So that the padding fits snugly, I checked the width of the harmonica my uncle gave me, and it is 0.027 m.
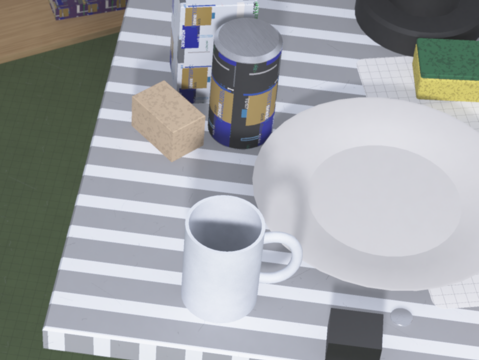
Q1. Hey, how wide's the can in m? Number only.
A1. 0.06

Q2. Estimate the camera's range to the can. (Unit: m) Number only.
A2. 1.38

